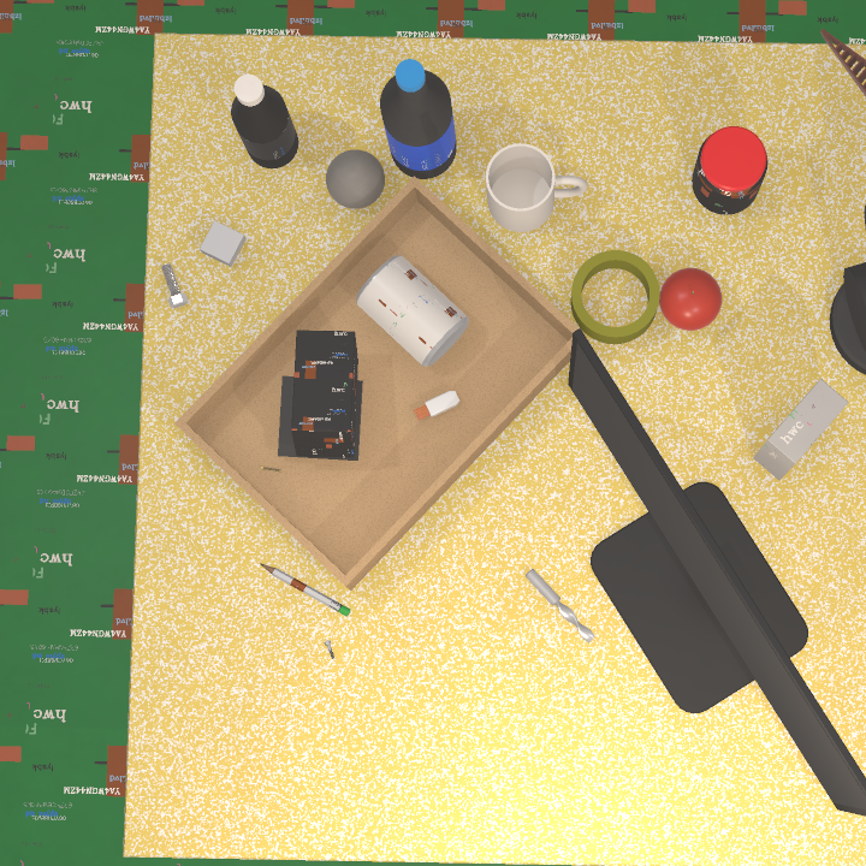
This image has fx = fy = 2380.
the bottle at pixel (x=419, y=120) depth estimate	2.5 meters
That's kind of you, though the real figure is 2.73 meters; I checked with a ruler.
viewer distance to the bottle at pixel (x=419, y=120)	2.73 meters
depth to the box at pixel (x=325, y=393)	2.8 meters
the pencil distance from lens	2.88 meters
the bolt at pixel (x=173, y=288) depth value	2.93 meters
